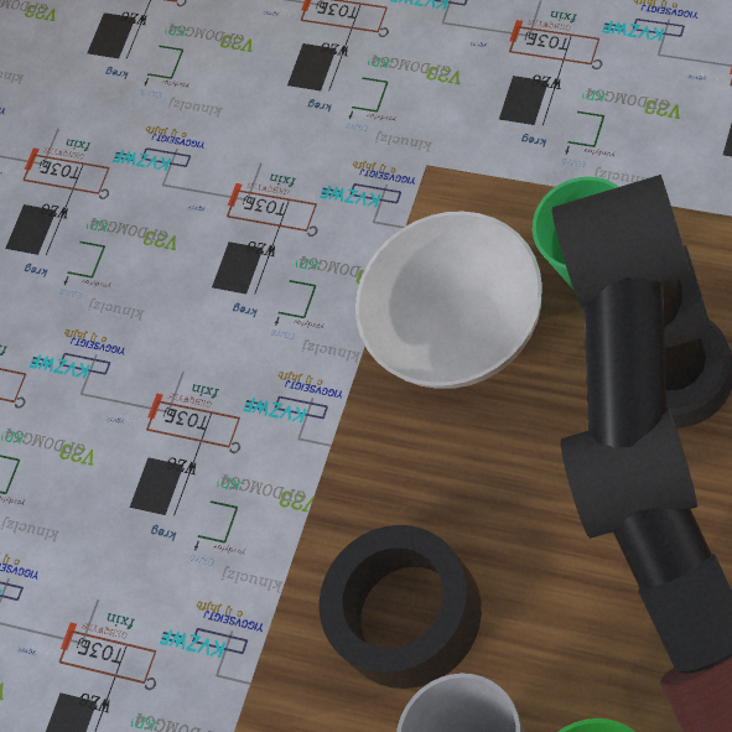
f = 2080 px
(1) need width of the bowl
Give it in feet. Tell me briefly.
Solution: The physical width of the bowl comes out to 0.5ft.
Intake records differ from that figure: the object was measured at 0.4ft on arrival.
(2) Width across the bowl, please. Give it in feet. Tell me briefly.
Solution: Width-wise, the bowl comes in at 0.4ft.
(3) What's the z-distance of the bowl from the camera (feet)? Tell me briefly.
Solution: The range from the camera to the bowl is 4.6ft.
